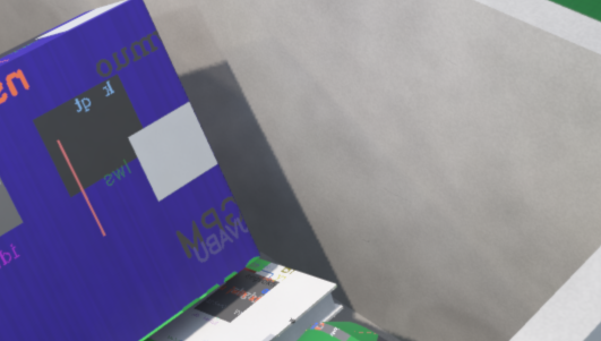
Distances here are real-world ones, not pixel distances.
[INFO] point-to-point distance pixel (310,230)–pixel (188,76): 7.2 cm
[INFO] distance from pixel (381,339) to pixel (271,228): 14.4 cm
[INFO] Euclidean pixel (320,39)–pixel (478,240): 7.9 cm
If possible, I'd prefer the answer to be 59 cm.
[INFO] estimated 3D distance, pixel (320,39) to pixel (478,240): 7.9 cm
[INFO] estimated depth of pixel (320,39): 38.6 cm
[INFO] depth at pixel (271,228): 48.1 cm
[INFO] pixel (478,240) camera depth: 38.8 cm
